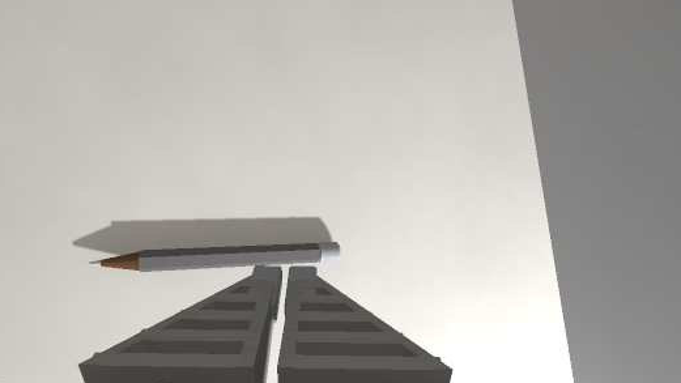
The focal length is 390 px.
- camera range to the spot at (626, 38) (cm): 27
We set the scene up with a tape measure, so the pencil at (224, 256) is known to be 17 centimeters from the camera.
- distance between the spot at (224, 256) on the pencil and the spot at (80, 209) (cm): 6.3
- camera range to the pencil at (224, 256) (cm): 17
